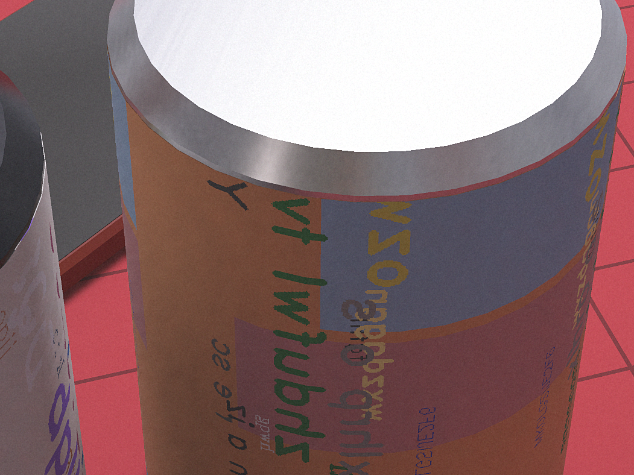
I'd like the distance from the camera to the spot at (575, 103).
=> around 23.7 centimetres
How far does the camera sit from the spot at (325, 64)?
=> around 24.1 centimetres
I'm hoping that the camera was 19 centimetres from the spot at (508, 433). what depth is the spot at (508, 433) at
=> around 27 centimetres
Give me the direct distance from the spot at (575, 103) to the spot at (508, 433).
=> around 5.8 centimetres
